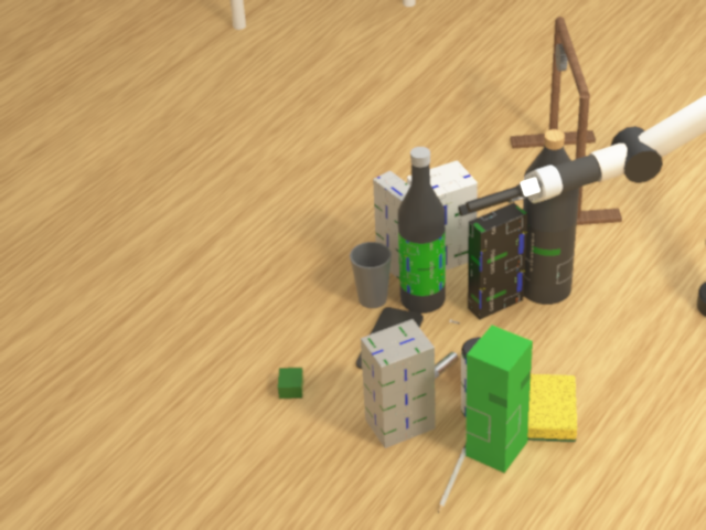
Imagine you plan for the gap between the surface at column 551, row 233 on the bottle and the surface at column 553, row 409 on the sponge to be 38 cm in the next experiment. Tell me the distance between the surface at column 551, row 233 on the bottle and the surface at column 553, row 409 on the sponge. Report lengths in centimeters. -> 29
